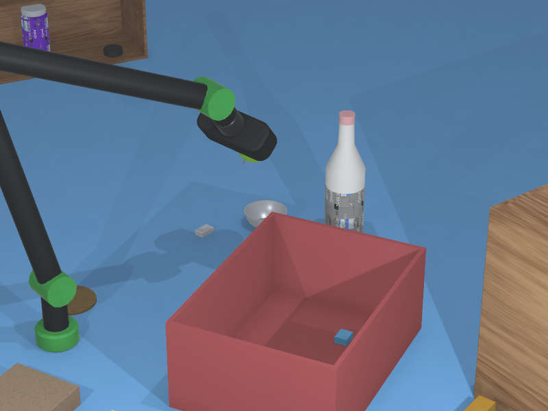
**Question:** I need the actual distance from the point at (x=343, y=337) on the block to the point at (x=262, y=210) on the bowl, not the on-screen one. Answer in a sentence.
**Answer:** A string stretched from the point at (x=343, y=337) on the block to the point at (x=262, y=210) on the bowl would measure 1.6 feet.

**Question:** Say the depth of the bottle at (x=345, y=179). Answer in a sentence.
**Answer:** Measured from the camera, the bottle at (x=345, y=179) is 8.8 feet away.

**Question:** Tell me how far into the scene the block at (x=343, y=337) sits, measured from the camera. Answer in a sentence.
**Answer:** Measured from the camera, the block at (x=343, y=337) is 8.3 feet away.

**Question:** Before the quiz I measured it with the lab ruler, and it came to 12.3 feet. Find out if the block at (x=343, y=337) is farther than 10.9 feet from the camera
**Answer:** yep

